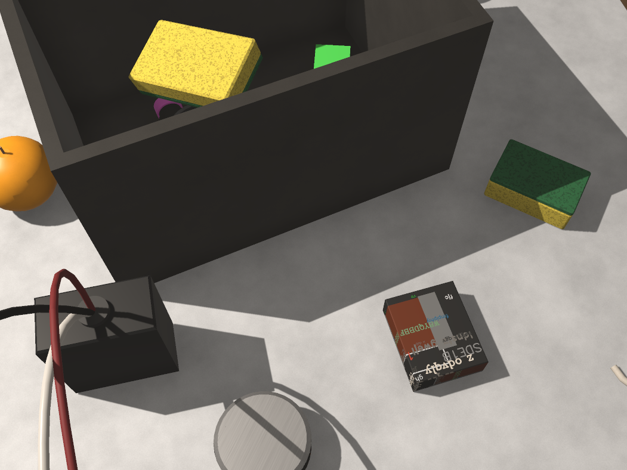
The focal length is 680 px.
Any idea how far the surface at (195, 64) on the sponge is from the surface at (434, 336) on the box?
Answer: 34.9 cm
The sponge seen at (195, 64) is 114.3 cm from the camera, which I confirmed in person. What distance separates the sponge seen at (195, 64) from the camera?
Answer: 114.3 cm
